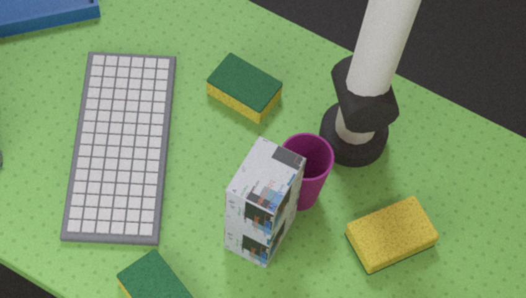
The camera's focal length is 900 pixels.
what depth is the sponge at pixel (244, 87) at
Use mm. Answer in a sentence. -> The distance between the lens and the sponge at pixel (244, 87) is 1284 mm.
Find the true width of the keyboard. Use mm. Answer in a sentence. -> The span of the keyboard from edge to edge is 129 mm.
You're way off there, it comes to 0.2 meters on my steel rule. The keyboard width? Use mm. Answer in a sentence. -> The true width of the keyboard is 200 mm.
